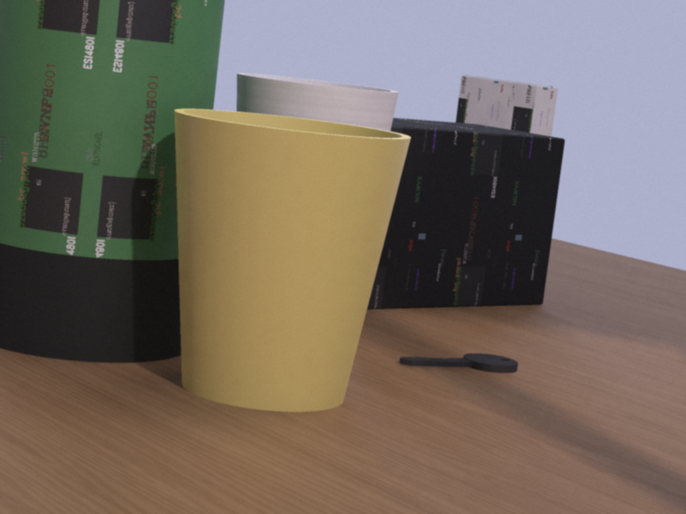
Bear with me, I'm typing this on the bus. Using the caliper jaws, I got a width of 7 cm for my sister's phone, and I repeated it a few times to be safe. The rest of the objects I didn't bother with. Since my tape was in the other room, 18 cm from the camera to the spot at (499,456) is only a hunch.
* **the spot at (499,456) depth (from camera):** 53 cm
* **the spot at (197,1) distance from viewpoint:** 60 cm
